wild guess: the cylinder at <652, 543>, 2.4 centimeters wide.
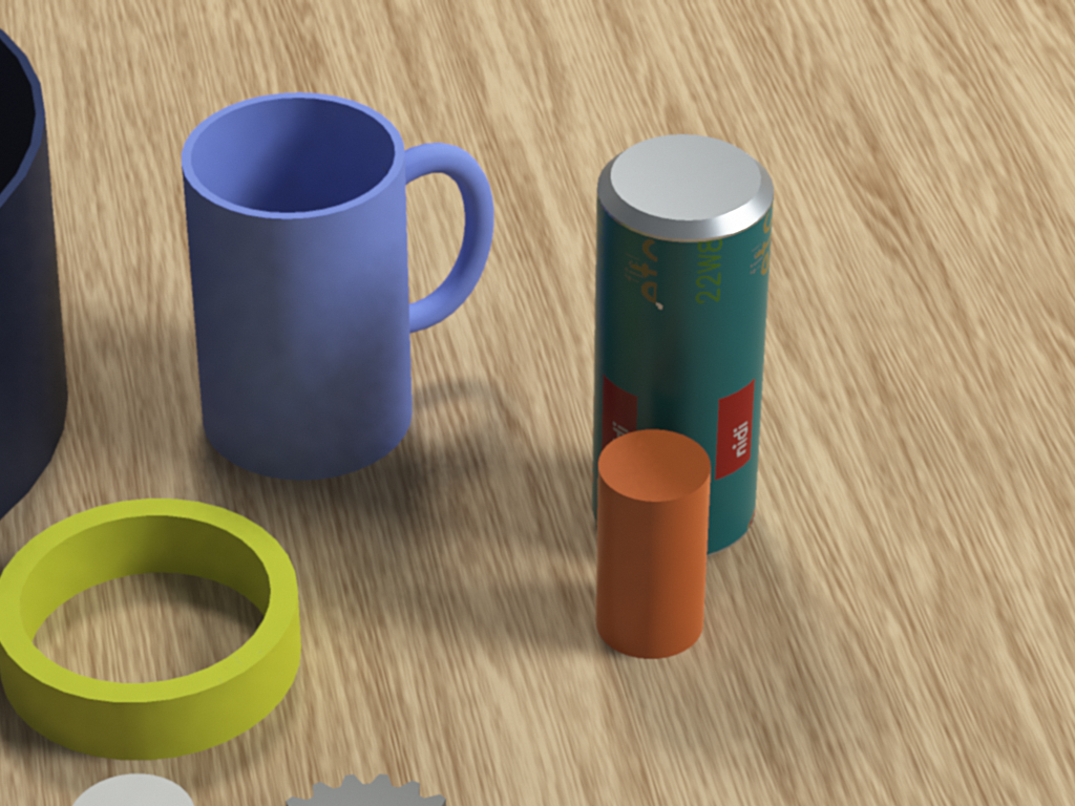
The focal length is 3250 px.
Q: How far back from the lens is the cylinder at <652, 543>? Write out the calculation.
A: True size: about 3.3 cm
Opposite edges: (597, 542), (706, 546)
Size in the image = sqrt((706 - 597)^2 + (546 - 542)^2) = 109 px
Distance from the camera = focal length * true size / size in the image = 3250 * 3.3 / 109 = 98.4 cm
